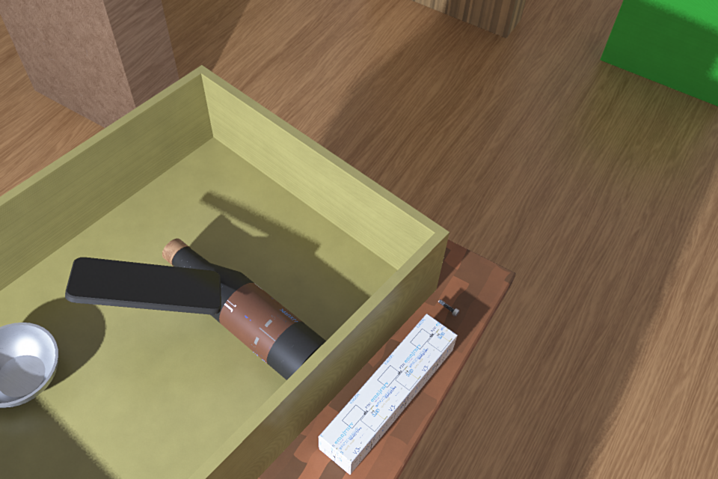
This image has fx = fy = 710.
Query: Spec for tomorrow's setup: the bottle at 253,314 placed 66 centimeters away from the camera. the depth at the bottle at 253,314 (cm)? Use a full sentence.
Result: Seen from the camera, the bottle at 253,314 lies at a depth of 77.4 centimeters.
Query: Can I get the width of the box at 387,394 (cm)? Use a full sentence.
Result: The width across the box at 387,394 works out to 4.8 centimeters.
